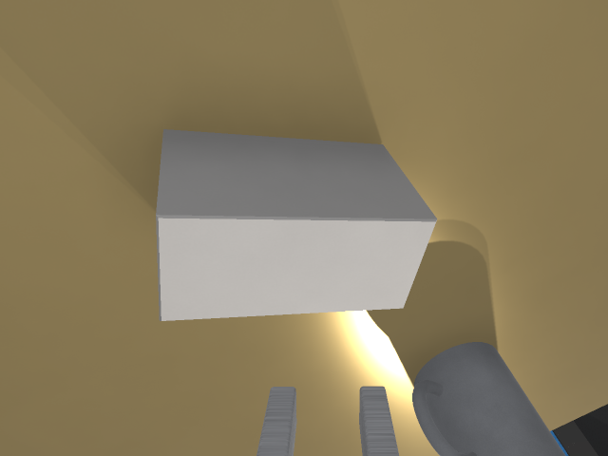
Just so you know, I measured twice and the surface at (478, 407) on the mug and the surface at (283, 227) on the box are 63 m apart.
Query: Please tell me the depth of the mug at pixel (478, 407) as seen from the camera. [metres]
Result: 0.325 m.
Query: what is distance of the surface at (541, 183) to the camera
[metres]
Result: 0.279 m.
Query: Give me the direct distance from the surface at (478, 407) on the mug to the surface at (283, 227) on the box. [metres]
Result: About 0.241 m, going by the photo. Is 63 m a typo?
